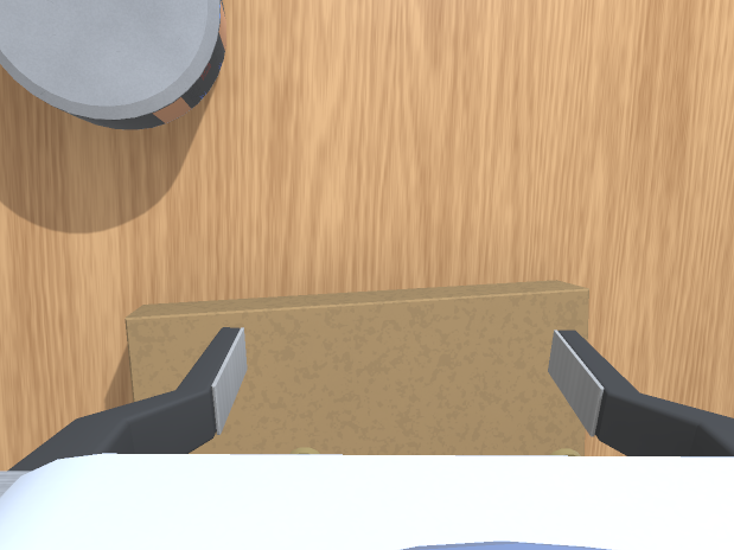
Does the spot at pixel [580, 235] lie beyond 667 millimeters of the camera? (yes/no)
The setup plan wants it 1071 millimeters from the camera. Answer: No.
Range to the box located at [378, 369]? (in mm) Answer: ~225 millimeters.
